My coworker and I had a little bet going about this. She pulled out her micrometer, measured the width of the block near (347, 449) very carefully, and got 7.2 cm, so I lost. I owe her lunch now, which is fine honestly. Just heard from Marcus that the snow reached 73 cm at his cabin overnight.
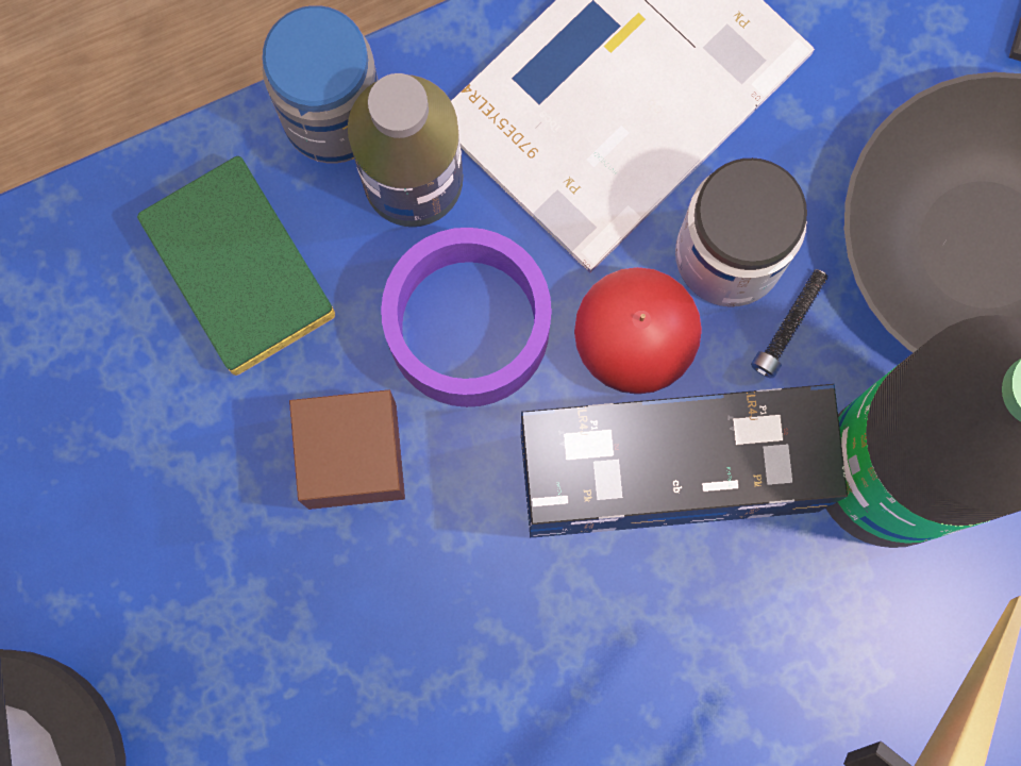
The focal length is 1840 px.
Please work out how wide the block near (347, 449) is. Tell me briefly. It's 7.2 cm.
